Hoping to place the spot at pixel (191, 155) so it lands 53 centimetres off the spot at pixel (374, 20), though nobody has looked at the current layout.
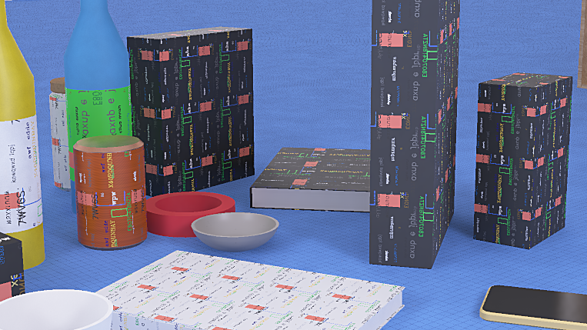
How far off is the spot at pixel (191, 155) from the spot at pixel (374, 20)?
40 centimetres
